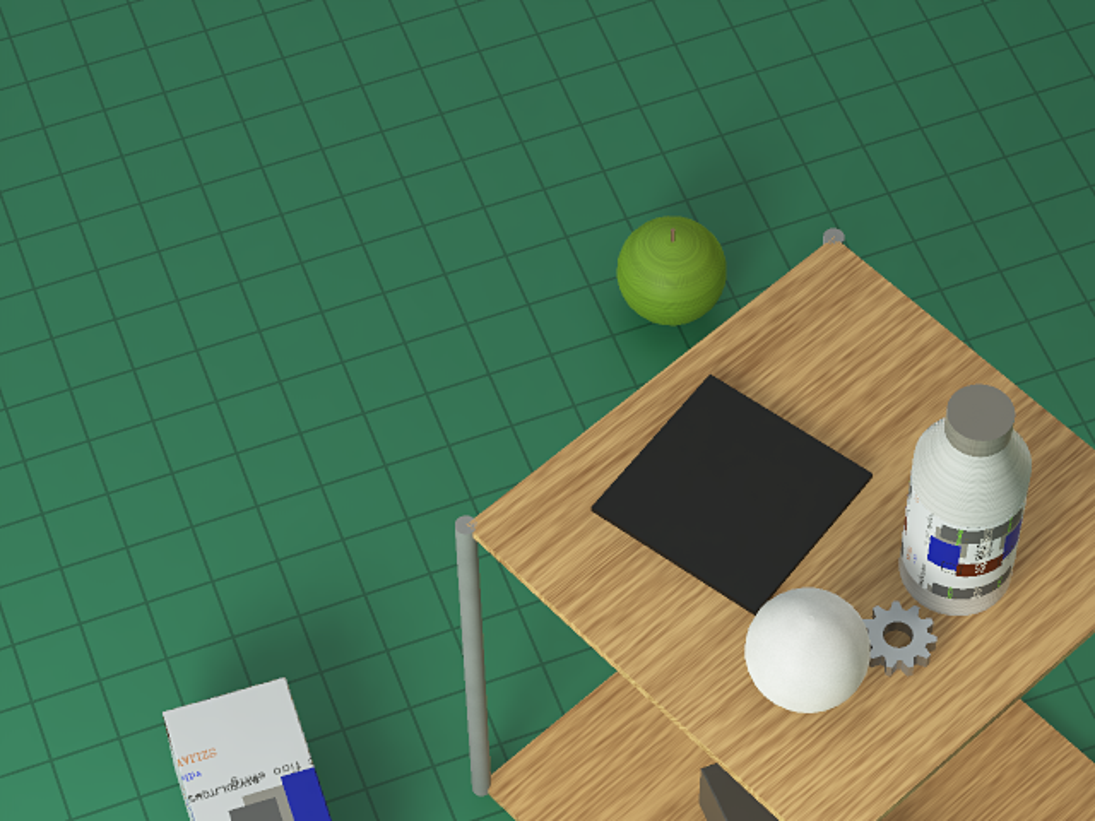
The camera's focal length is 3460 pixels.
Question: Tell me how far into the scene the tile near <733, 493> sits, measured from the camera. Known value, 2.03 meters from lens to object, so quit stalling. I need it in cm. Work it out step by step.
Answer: Depth ≈ 203.0 cm (as stated)
No estimate is needed, so the answer is 203.0 cm.
